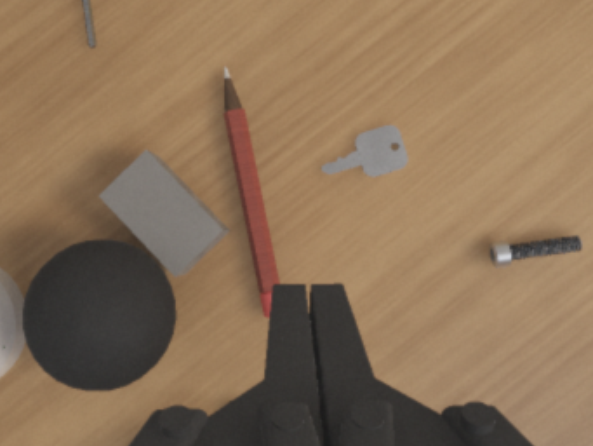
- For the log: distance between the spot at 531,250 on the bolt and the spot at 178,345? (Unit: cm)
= 17.3
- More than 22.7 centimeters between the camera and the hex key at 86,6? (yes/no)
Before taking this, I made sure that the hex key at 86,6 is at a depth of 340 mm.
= yes
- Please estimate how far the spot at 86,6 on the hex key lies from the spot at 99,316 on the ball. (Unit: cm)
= 16
